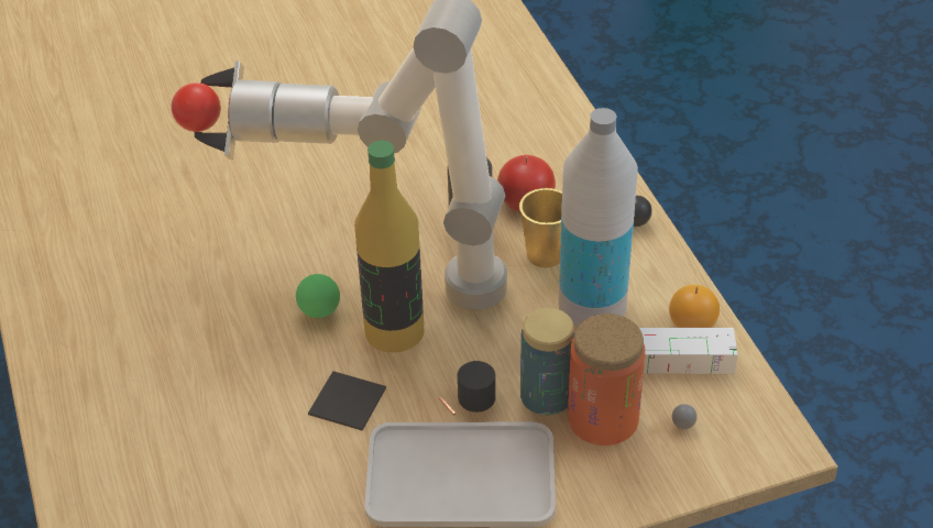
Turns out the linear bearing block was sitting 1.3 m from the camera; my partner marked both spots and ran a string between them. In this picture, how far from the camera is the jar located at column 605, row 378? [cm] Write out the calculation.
True size ≈ 8.1 cm
Opposite edges: (570, 376), (642, 382)
Size in pixels = √((642 - 570)² + (382 - 376)²) = 72 px
Focal length ≈ 1510 px
Depth = focal length · true size / size in pixels = 1510 · 8.1 / 72 = 169.9 cm
